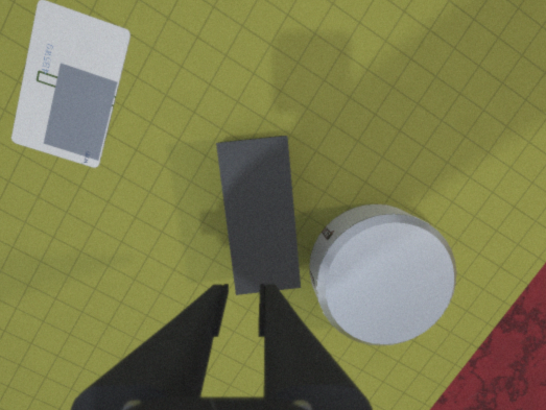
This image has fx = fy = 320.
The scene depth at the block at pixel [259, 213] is 7 inches.
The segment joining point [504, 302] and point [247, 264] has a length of 8 inches.
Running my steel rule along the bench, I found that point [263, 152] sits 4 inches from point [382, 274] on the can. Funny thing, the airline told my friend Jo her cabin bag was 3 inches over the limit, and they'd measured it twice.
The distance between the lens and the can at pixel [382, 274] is 8 inches.
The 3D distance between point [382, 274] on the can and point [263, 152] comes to 4 inches.
